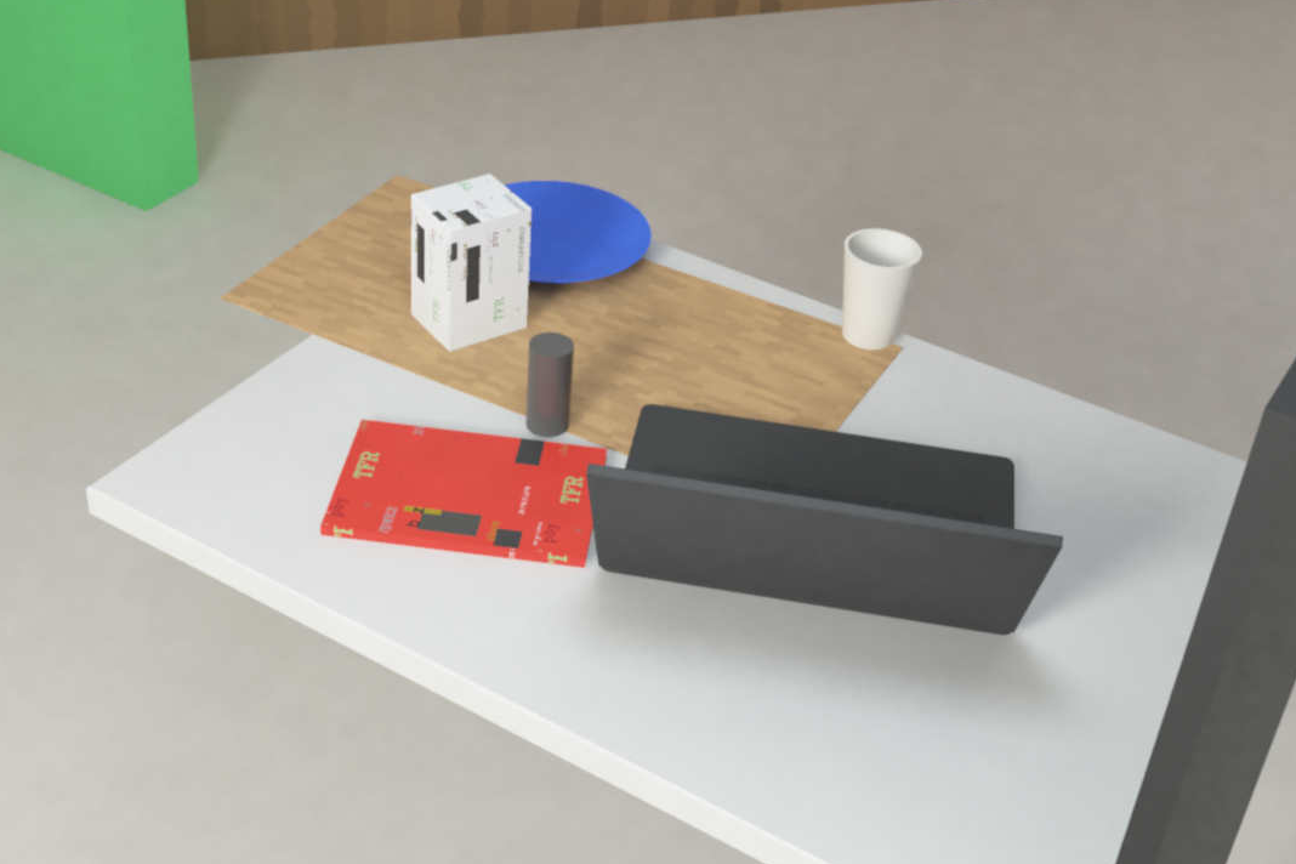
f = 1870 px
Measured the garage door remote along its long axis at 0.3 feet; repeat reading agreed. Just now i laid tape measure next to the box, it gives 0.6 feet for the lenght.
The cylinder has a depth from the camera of 6.3 feet.
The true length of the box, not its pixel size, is 0.6 feet.
